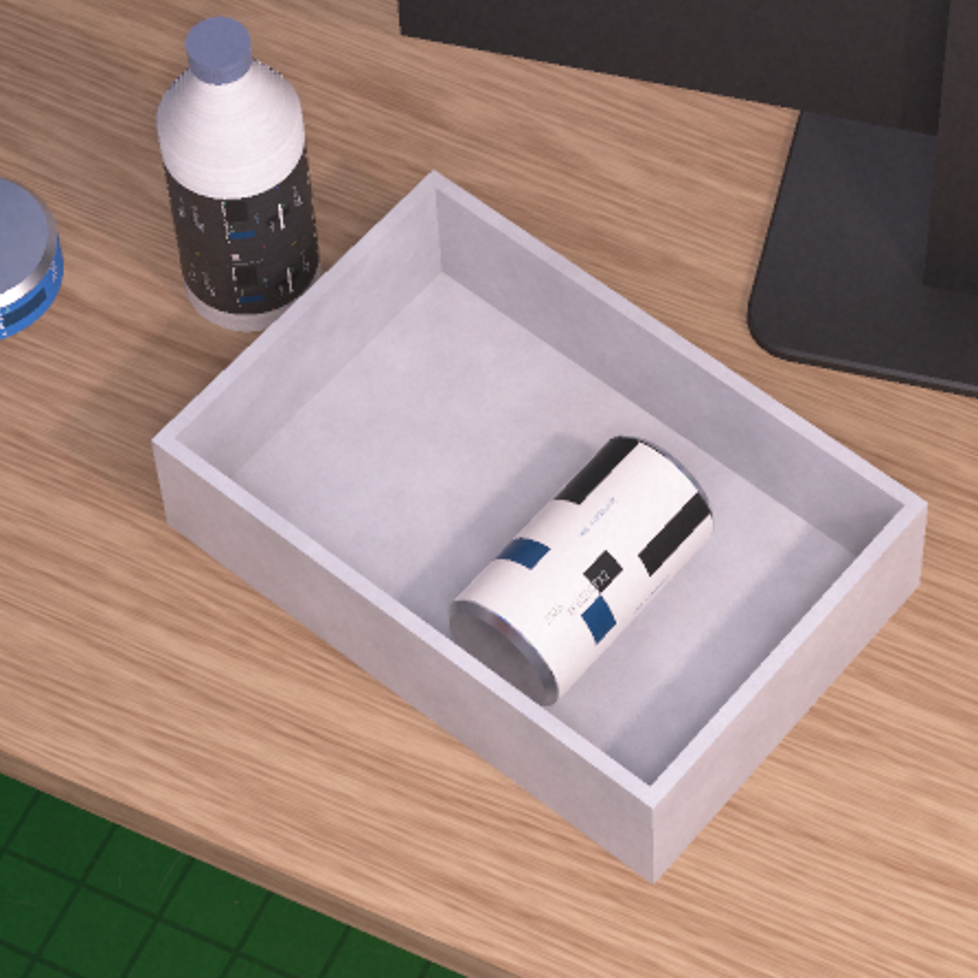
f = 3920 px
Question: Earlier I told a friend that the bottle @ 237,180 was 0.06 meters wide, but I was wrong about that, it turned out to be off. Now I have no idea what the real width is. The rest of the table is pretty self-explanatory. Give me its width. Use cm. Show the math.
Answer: Distance from the camera ≈ 186.1 cm
Edge pixels: (166, 186), (307, 162)
Apparent size = √((307 − 166)² + (186 − 162)²) = 143 px
Actual size = distance from the camera × apparent size / focal length = 186.1 × 143 / 3920 = 6.8 cm
